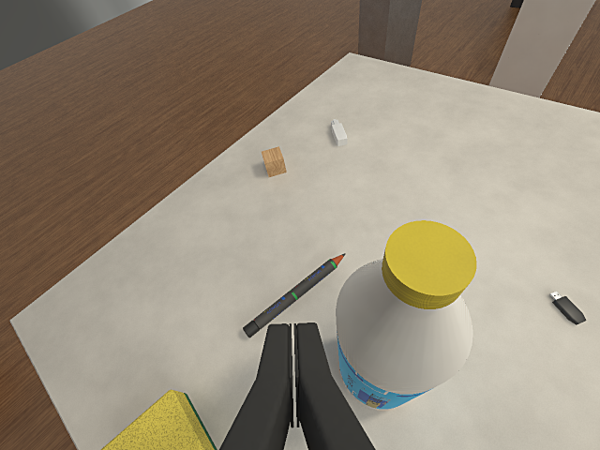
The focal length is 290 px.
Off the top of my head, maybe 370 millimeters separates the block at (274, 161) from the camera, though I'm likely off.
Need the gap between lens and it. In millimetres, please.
418

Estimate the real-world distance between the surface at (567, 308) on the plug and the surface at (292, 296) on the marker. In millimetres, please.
265

